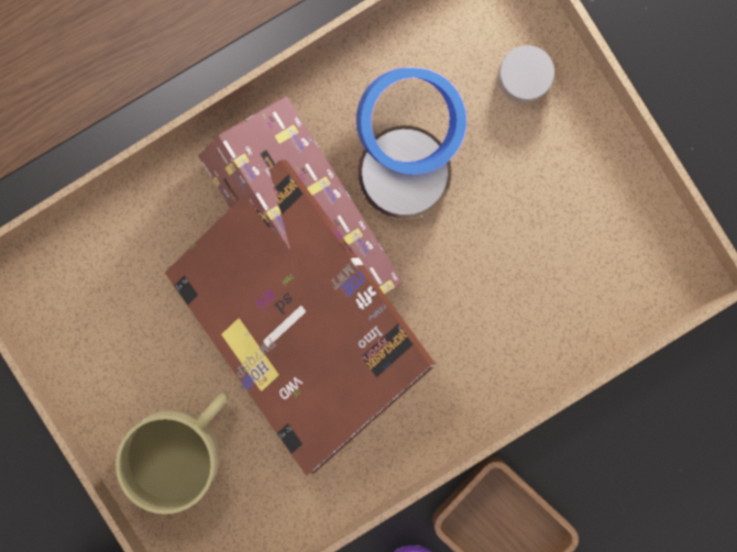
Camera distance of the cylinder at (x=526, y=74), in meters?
about 1.99 meters
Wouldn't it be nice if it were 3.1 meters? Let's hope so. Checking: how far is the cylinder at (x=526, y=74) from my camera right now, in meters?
about 1.99 meters
